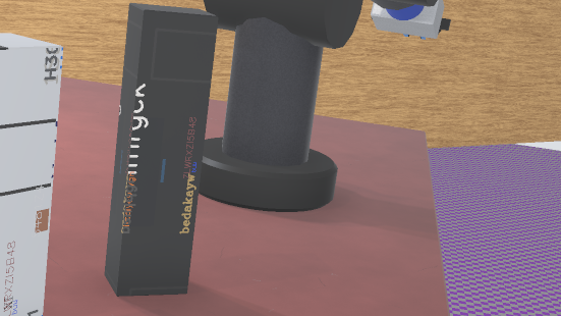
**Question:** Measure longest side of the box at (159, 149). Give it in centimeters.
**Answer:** 18.5

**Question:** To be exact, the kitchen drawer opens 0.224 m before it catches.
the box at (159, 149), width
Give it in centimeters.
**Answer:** 5.4

